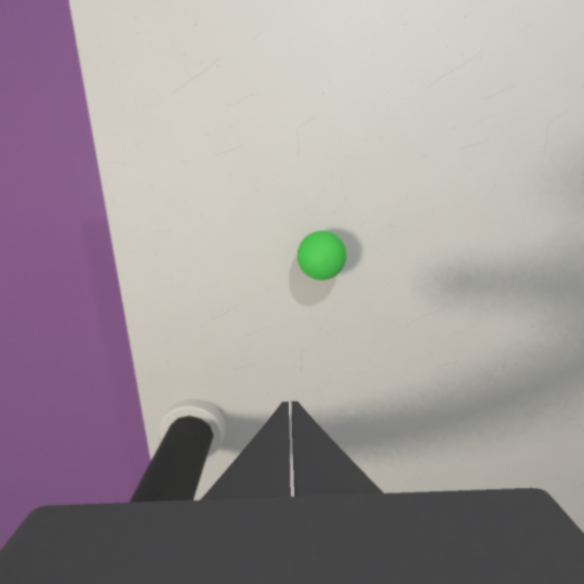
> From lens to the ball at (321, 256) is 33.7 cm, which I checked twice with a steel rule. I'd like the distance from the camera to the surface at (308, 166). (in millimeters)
363 mm
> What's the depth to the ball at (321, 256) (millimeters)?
337 mm
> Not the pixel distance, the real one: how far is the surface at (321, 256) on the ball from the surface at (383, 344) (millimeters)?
161 mm
